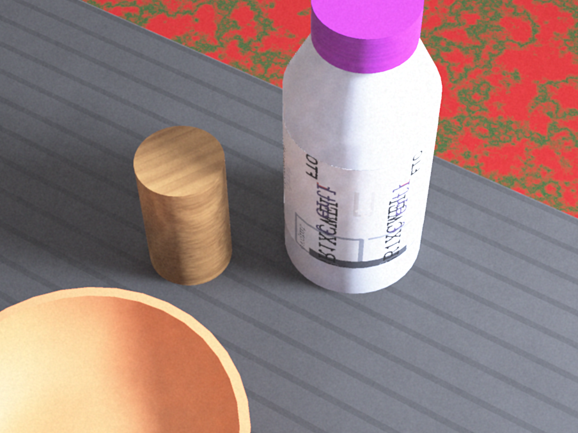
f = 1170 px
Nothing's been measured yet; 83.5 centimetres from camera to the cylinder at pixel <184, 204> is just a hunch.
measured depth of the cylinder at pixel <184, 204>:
35.1 centimetres
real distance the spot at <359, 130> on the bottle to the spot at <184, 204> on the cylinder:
6.2 centimetres
